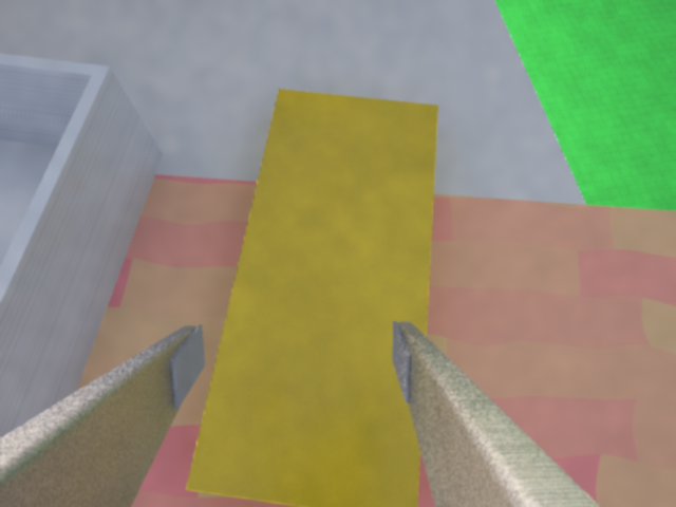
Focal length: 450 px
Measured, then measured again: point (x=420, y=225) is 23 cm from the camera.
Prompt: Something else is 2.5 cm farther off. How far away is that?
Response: 25.5 cm.

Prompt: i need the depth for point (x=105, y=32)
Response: 31.4 cm.

